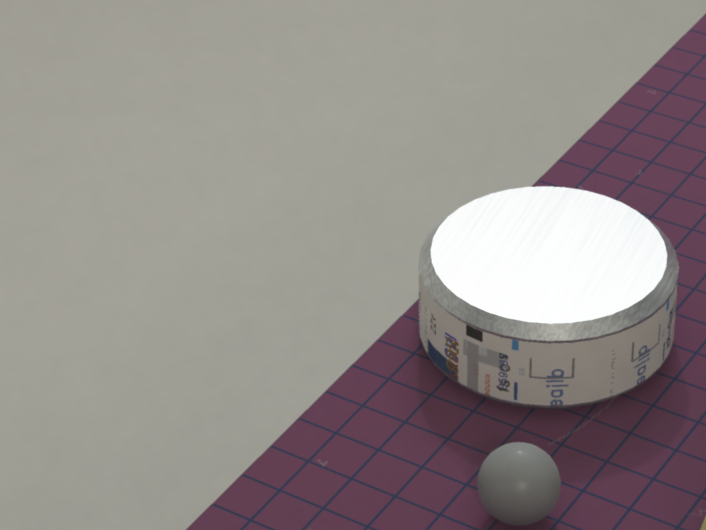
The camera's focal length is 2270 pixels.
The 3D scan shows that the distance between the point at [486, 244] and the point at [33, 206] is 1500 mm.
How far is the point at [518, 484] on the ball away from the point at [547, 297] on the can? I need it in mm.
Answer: 88 mm
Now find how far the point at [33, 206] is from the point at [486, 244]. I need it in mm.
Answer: That's given as 1500 mm.
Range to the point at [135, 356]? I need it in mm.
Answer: Depth: 2110 mm.
